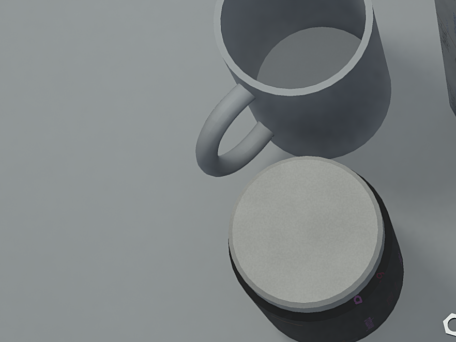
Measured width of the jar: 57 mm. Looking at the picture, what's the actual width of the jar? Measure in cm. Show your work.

Real size ~ 5.7 cm (your figure)
There's nothing to calculate: the width is 5.7 cm.
